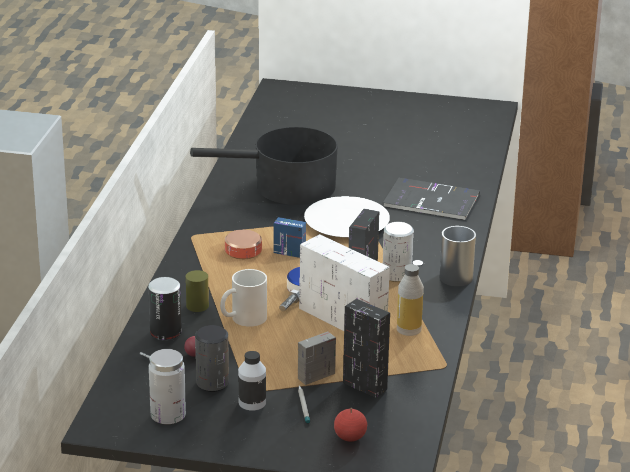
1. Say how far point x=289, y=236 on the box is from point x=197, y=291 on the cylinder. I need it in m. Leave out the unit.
0.31
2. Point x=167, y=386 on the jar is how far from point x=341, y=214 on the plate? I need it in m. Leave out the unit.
0.94
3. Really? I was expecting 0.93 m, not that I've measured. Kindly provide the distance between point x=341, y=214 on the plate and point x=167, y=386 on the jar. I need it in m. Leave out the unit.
0.94
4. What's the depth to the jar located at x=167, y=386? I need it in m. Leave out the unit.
3.34
